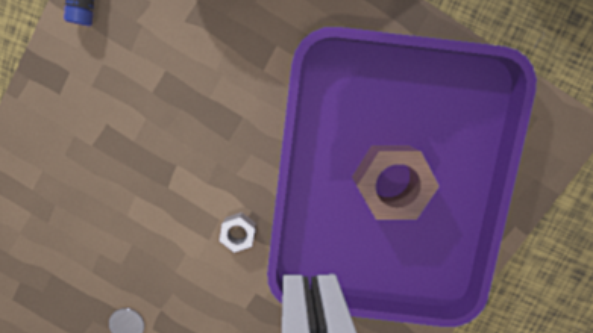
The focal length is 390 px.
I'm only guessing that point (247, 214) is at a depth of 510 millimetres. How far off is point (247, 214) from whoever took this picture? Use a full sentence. The camera is separated from point (247, 214) by 243 millimetres.
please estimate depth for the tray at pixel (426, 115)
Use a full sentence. The distance between the lens and the tray at pixel (426, 115) is 229 millimetres.
